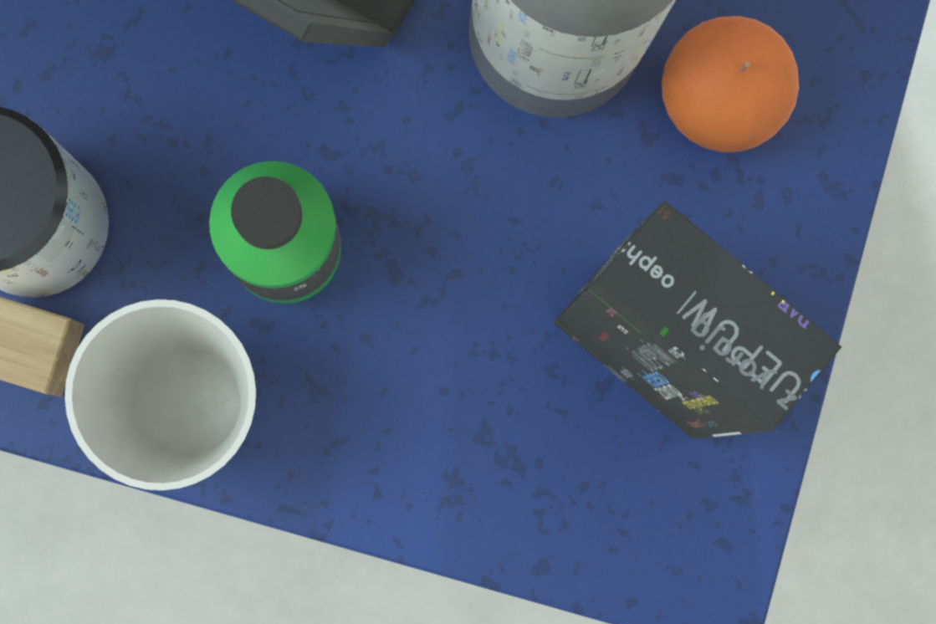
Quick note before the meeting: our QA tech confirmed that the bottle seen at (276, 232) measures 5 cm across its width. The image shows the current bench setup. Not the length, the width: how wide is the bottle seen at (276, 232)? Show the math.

Actual size = 5.0 cm (from the question)
No estimate is needed, so the answer is 5.0 cm.
